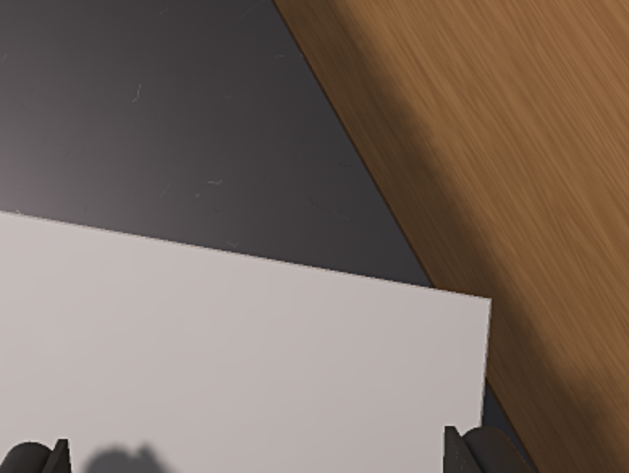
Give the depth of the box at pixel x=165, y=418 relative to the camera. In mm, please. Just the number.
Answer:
157
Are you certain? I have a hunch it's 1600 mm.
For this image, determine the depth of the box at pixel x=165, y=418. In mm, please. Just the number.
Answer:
157
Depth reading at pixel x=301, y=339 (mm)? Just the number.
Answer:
166
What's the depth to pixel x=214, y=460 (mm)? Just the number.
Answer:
157
